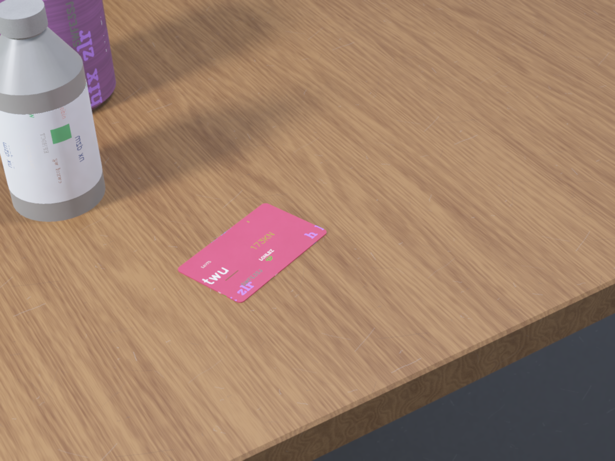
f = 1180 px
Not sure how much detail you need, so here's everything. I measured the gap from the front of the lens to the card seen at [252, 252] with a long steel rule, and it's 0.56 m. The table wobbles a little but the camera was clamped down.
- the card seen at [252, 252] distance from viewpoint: 0.56 m.
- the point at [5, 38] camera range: 0.54 m.
